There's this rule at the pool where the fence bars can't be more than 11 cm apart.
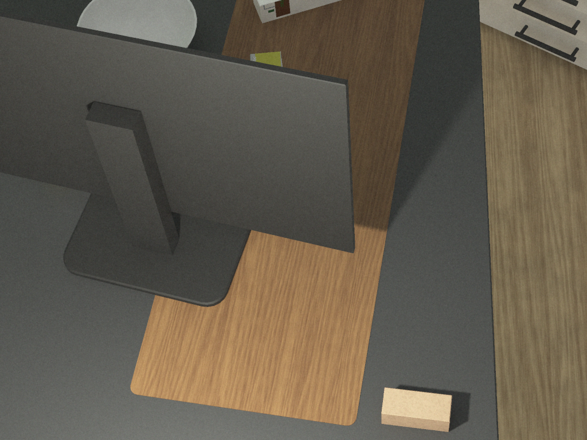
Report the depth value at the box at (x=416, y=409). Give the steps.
Actual span ≈ 7.6 cm
Edge pixels: (382, 405), (450, 413)
Span in pixels = √((450 - 382)² + (413 - 405)²) = 68 px
Focal length ≈ 1140 px
Distance = focal length · actual span / span in pixels = 1140 · 7.6 / 68 = 127.4 cm
